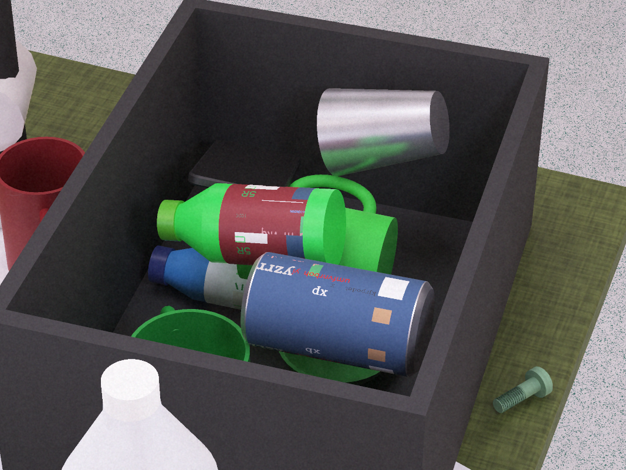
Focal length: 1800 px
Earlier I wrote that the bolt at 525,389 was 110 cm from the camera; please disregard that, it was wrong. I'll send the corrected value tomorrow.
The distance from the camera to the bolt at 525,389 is 134.1 cm.
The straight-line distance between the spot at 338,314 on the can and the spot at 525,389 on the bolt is 20.8 cm.
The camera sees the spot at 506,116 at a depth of 143 cm.
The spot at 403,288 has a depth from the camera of 120.6 cm.
